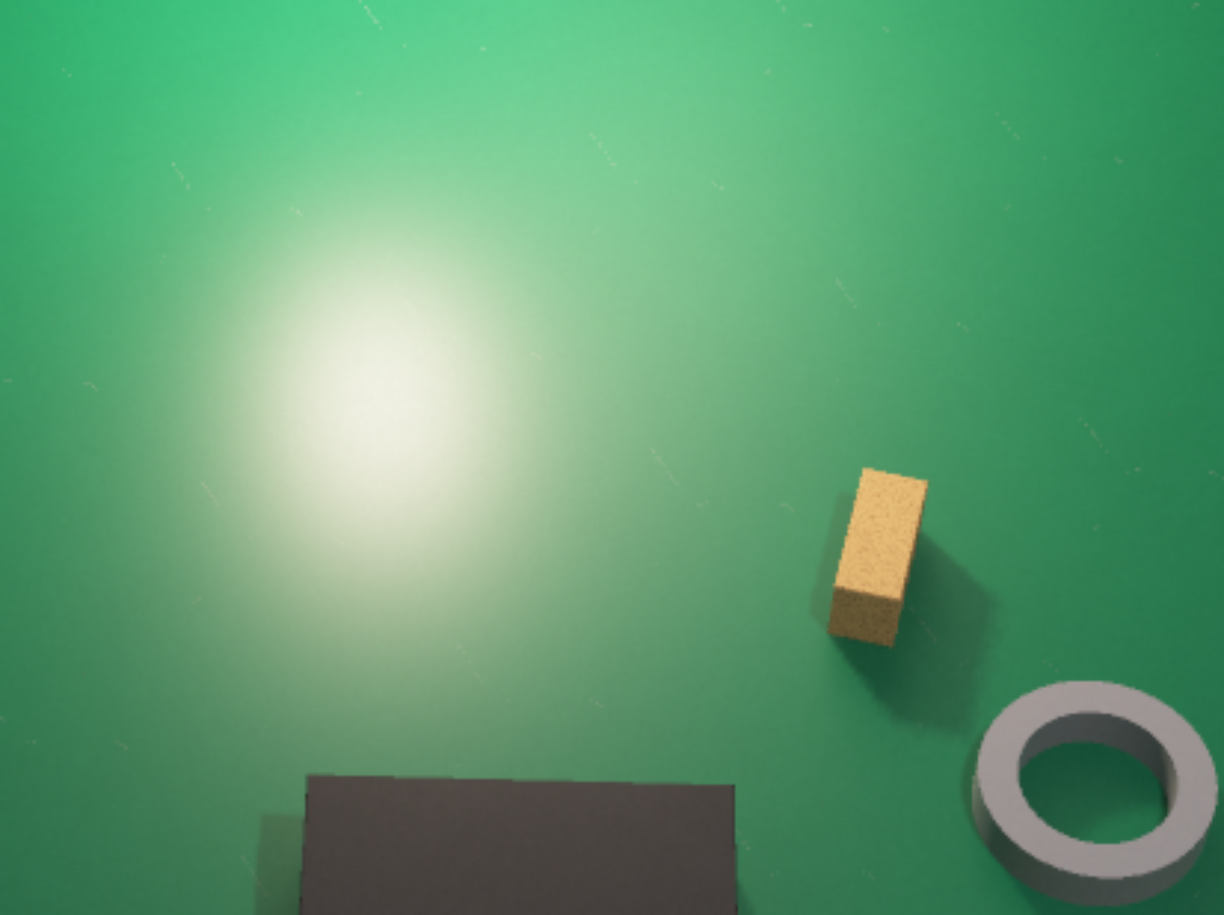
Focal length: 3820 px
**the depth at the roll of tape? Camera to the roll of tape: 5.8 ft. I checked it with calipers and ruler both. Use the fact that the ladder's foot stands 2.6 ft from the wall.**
That's 5.8 ft.

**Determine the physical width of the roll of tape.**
0.4 ft

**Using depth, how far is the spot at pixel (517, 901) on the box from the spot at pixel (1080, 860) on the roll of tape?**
0.9 ft

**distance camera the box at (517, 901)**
The depth is 5.5 ft.

